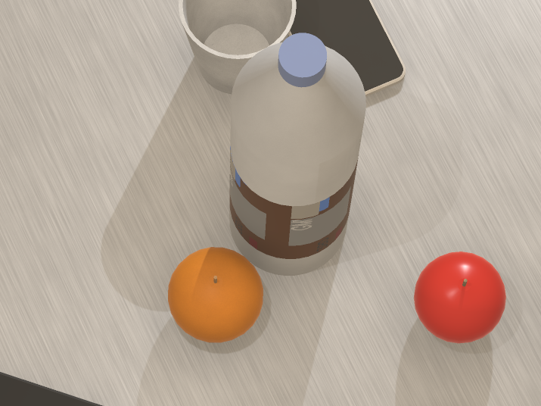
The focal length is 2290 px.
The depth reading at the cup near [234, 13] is 5.7 ft.
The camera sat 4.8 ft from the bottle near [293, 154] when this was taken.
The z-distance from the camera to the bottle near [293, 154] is 4.8 ft.
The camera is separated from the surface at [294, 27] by 5.7 ft.
